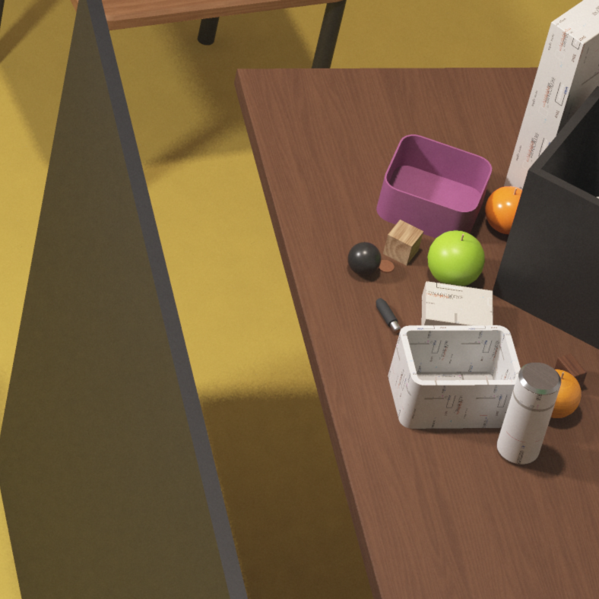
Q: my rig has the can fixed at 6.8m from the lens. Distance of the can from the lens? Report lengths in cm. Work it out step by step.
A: Distance = 680.0 cm (given)
So the depth is 680.0 cm.
